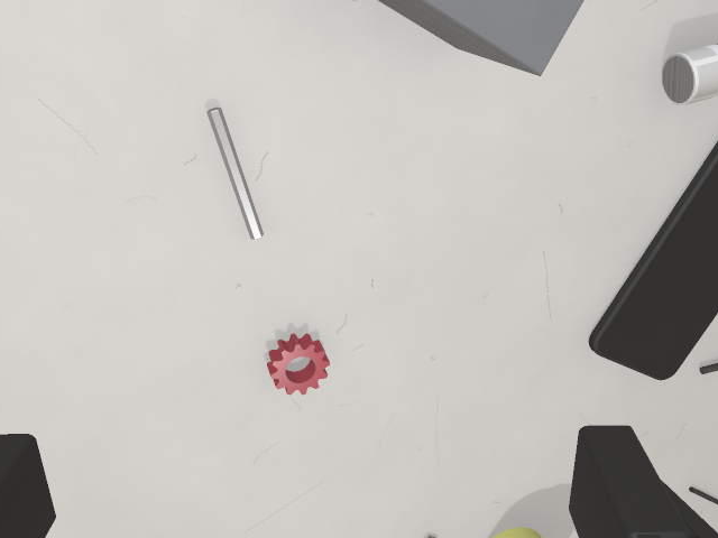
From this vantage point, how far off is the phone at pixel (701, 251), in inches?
16.1 inches

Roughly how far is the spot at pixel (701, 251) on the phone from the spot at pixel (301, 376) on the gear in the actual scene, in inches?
9.6 inches

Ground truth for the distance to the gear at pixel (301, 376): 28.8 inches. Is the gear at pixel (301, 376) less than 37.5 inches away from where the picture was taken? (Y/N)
Y

